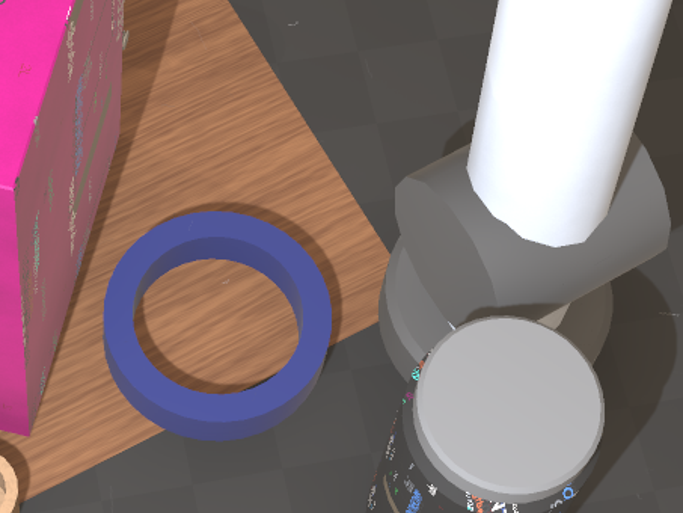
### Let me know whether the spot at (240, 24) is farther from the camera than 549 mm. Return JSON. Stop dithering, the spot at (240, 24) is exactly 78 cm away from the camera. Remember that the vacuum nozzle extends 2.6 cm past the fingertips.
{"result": true}

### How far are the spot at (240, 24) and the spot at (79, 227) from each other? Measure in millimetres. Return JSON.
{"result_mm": 117}

